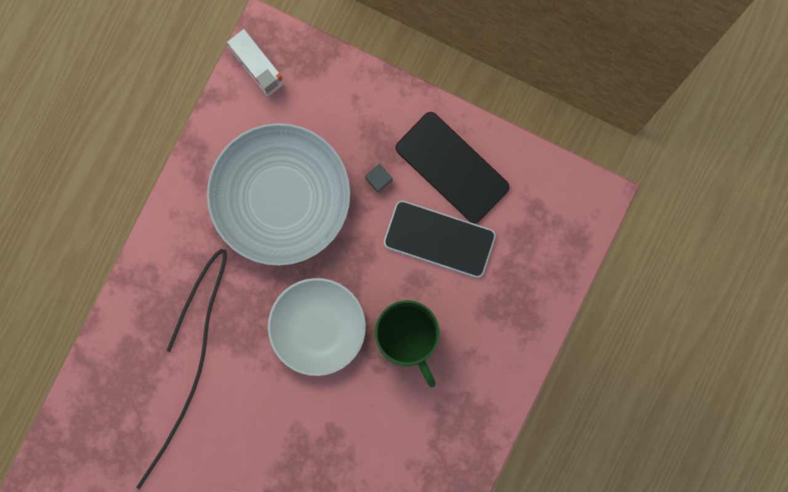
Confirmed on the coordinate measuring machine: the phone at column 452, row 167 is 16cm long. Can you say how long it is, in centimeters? 16cm.
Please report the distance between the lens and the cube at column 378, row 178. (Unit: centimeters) 251cm.
